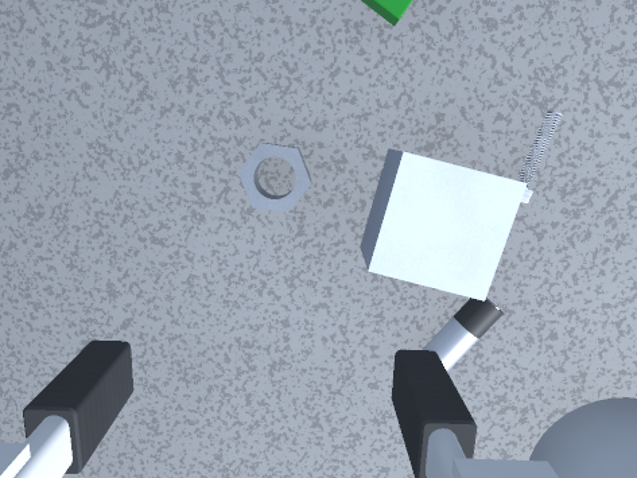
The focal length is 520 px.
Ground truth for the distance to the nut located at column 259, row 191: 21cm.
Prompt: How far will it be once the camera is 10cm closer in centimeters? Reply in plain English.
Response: Going by the figure you gave, it's 11cm.

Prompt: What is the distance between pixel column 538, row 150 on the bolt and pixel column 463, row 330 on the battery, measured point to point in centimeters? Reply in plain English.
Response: I get 7.8cm.

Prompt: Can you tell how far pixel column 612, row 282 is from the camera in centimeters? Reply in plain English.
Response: The depth is 22.9cm.

